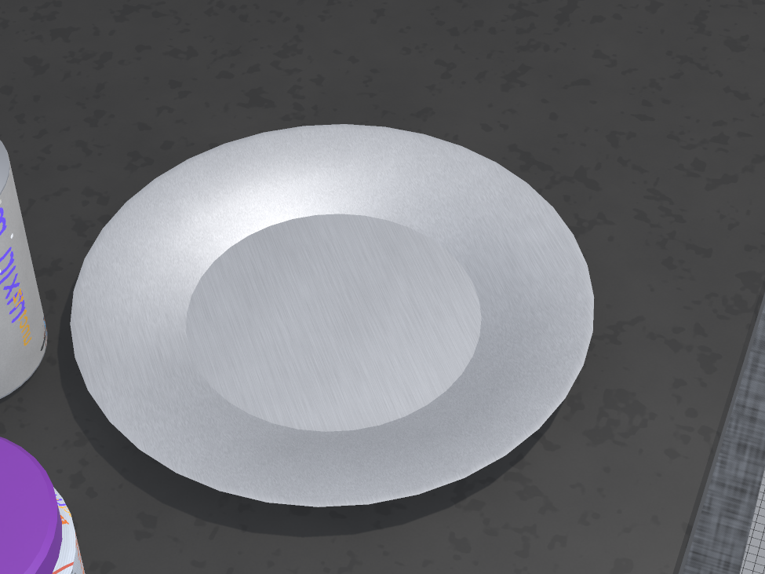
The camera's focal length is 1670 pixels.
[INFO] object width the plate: 22.8 cm
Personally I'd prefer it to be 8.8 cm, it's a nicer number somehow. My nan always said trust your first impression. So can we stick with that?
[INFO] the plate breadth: 22.8 cm
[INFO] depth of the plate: 74.9 cm
